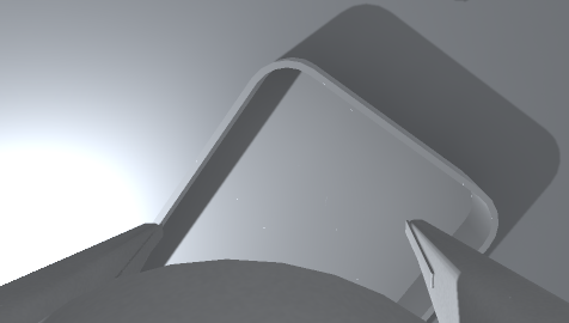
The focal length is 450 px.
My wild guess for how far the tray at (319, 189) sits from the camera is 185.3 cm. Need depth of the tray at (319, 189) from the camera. 23.3 cm
